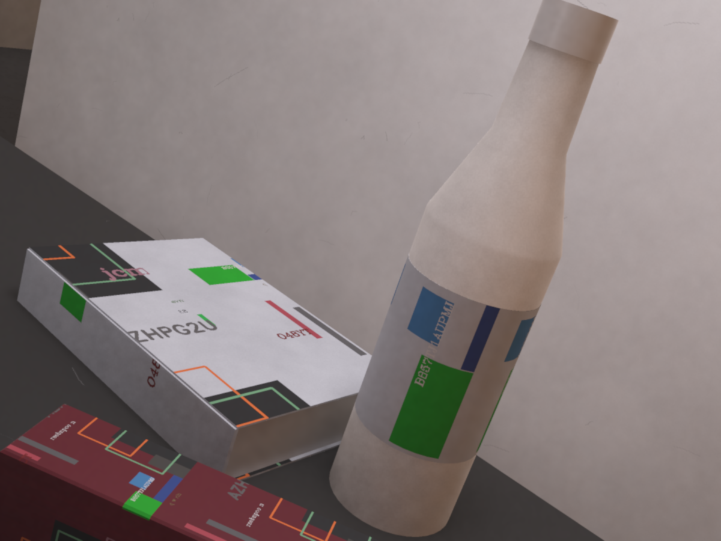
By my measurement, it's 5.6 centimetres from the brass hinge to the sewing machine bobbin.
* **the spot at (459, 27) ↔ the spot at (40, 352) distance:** 41.3 centimetres
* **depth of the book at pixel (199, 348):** 40.2 centimetres
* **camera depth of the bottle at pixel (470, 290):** 33.1 centimetres
